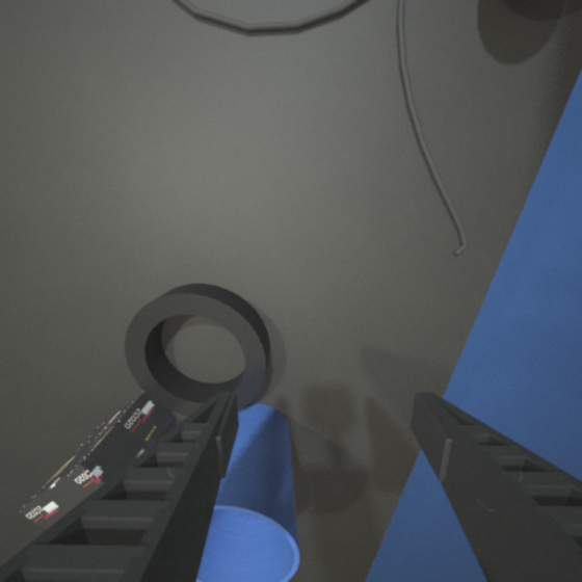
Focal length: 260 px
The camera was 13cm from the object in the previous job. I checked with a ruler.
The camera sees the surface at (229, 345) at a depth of 21.7cm.
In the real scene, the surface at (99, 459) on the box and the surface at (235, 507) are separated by 10.4cm, point to point.
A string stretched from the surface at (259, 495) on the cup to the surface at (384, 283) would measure 15.7cm.
